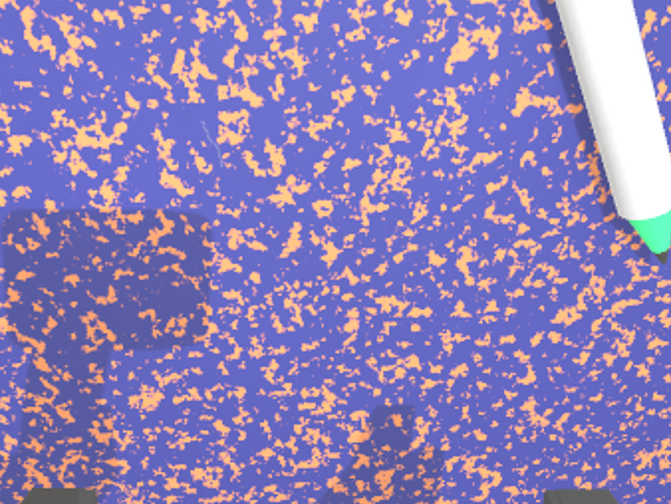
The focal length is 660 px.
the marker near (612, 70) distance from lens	160 mm
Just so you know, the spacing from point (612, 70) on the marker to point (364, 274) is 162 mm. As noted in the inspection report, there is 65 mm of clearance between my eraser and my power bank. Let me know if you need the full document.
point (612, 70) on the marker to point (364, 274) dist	162 mm
